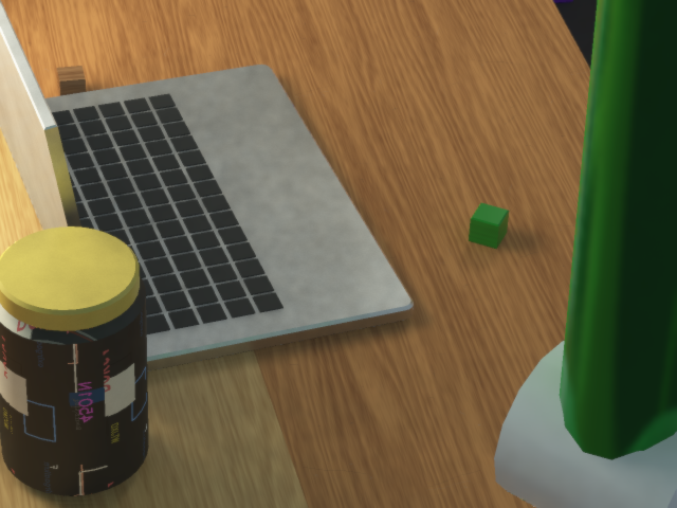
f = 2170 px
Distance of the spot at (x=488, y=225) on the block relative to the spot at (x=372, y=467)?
About 24 cm.
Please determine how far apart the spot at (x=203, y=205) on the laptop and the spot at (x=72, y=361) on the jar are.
About 30 cm.
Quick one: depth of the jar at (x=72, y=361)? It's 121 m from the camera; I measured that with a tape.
That 121 m doesn't fit this picture. I'd estimate 121 cm.
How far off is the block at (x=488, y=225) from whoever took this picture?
About 148 cm.
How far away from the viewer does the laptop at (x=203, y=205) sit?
About 149 cm.
